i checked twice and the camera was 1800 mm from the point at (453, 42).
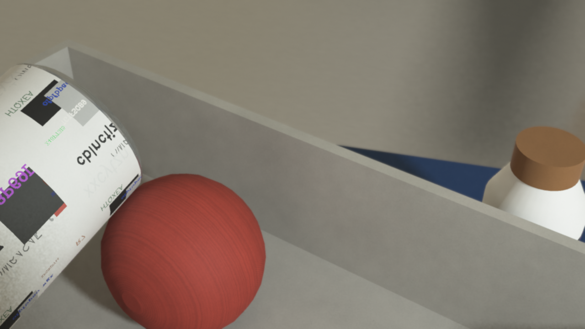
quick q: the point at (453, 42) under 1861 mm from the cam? Yes.
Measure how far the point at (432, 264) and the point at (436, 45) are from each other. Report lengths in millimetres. 1521 mm.
